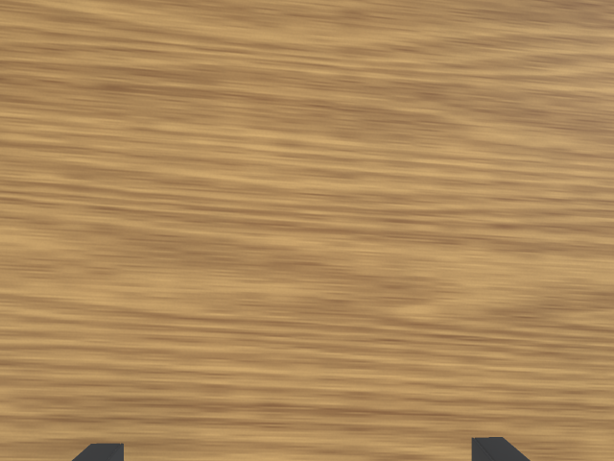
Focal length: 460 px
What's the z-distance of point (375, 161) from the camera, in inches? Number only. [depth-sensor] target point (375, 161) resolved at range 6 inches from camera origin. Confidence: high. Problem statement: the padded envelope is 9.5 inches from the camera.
6
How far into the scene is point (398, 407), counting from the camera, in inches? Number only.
6
